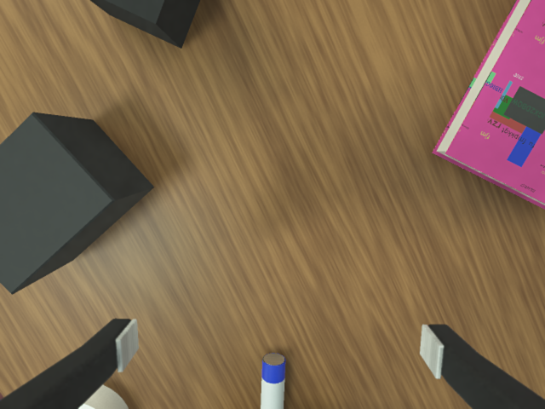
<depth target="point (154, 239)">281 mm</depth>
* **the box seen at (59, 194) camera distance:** 208 mm.
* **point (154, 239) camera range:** 281 mm.
